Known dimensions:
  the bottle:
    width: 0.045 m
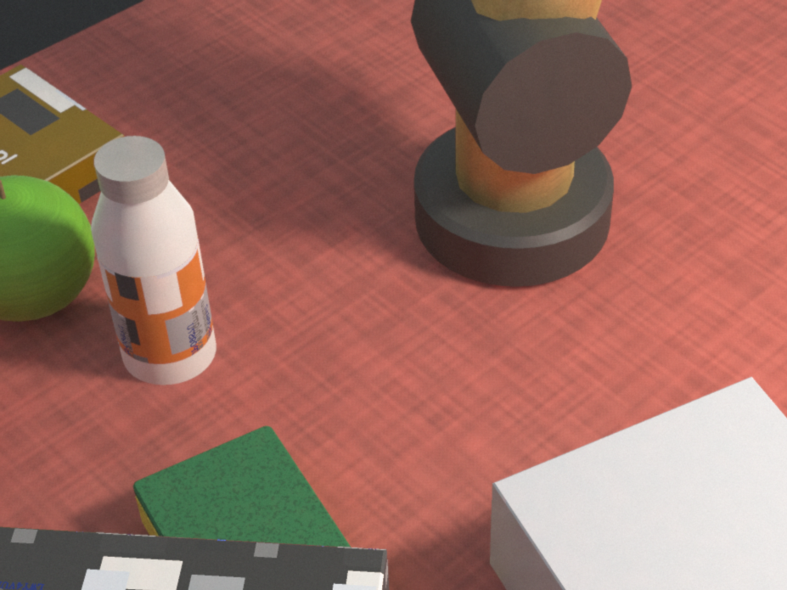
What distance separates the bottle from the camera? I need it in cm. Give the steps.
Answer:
Physical span ≈ 4.5 cm (given)
Edge pixels: (100, 269), (199, 251)
Apparent span = sqrt((199 - 100)^2 + (269 - 251)^2) = 101 px
Focal length ≈ 1530 px
Distance = focal length * physical span / apparent span = 1530 * 4.5 / 101 = 68.2 cm
